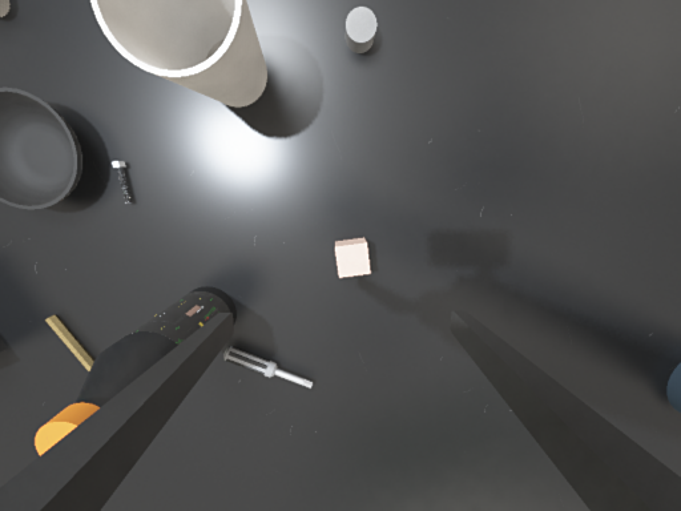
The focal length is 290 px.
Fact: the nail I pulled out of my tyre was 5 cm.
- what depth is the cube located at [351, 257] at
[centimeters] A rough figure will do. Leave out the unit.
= 27
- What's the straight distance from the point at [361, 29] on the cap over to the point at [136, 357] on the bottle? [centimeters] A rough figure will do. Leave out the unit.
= 29
